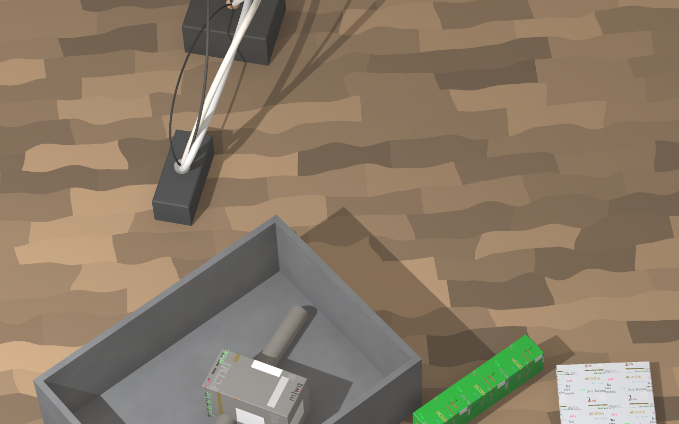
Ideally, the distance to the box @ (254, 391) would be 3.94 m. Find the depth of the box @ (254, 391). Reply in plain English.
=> Maybe 3.21 m.
